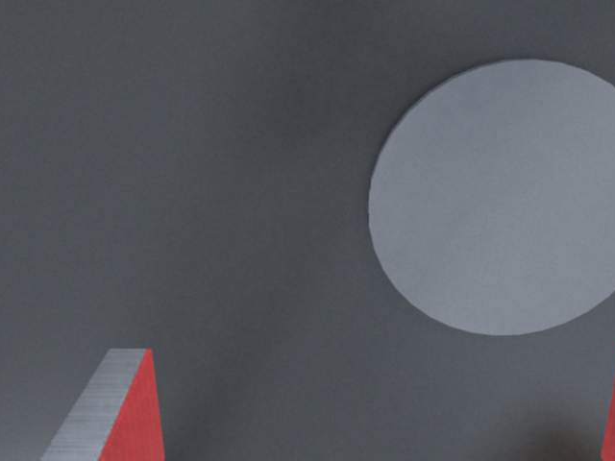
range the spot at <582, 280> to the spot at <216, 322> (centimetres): 12.6
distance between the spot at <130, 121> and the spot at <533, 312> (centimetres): 14.9
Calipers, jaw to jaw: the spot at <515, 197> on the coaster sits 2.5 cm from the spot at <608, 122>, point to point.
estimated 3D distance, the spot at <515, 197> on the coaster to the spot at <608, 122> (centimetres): 2.5
